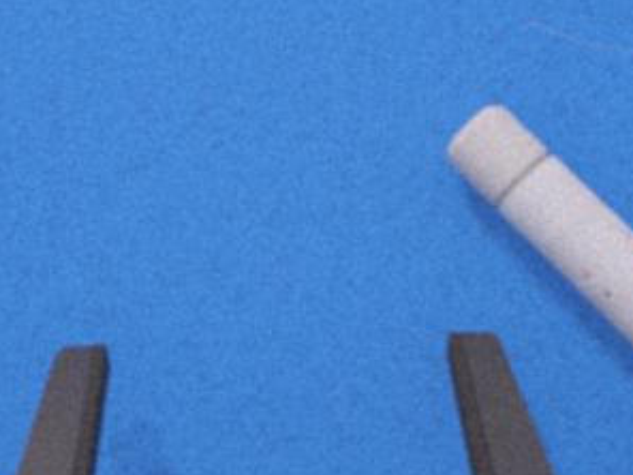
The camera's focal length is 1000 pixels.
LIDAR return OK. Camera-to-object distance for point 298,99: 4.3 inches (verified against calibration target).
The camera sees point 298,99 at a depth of 4.3 inches.
